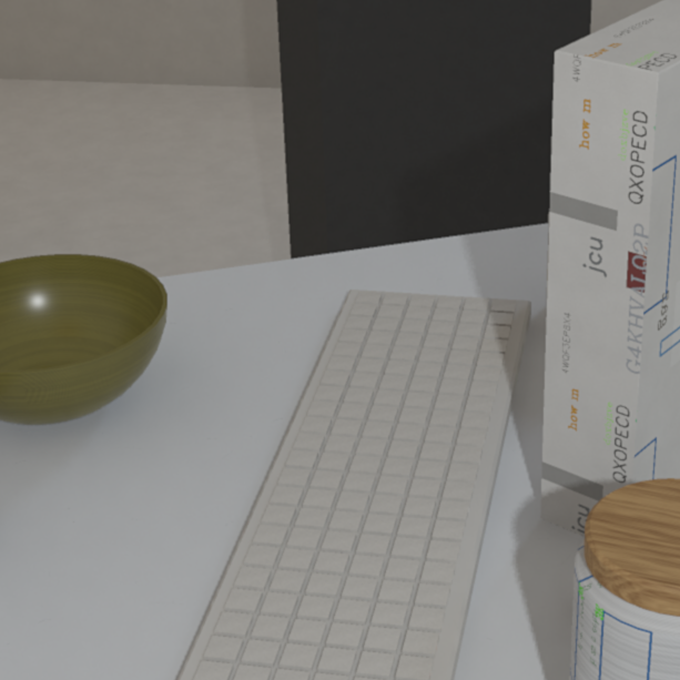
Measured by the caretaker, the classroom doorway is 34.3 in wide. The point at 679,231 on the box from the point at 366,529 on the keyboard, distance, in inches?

9.2

